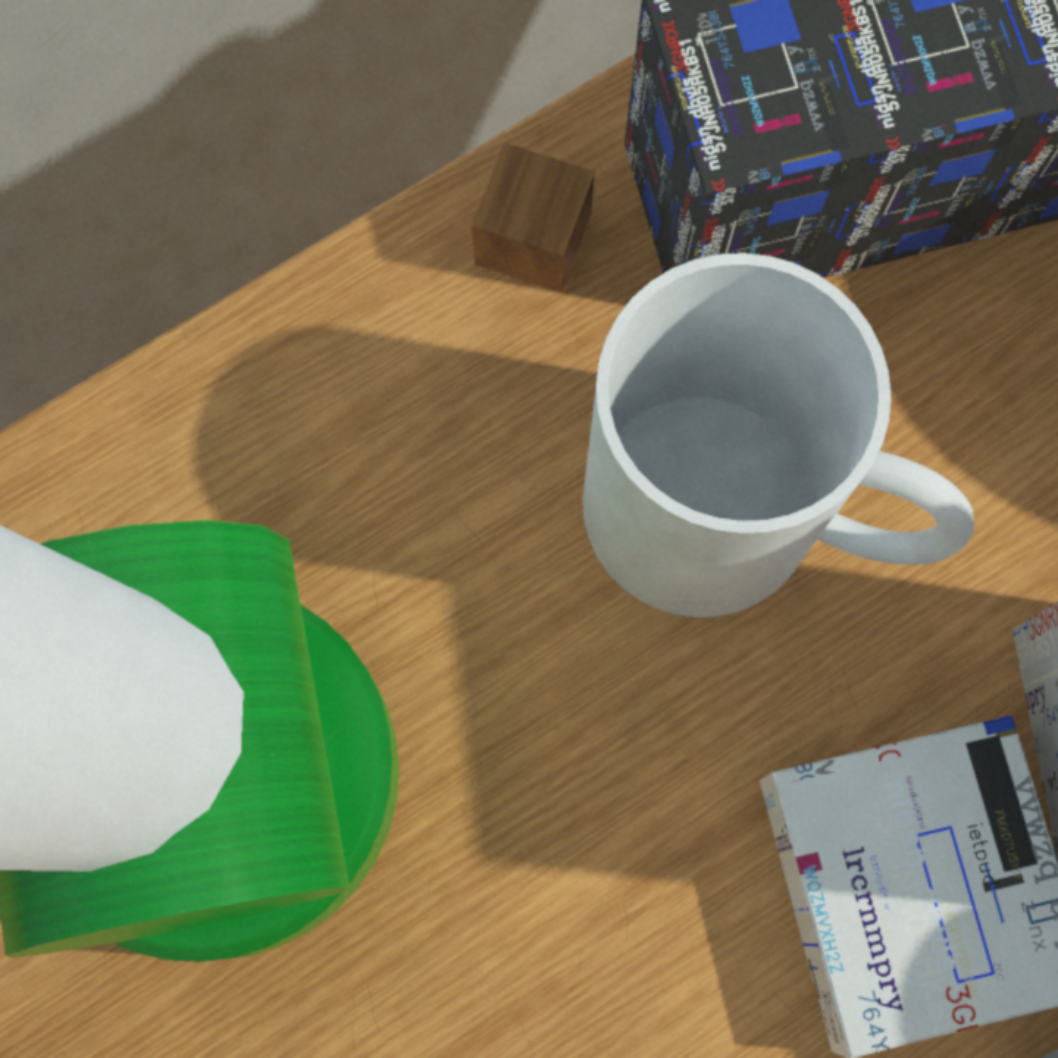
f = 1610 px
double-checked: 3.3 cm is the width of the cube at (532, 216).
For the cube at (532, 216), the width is 3.3 cm.
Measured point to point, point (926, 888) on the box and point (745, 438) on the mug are 15.1 cm apart.
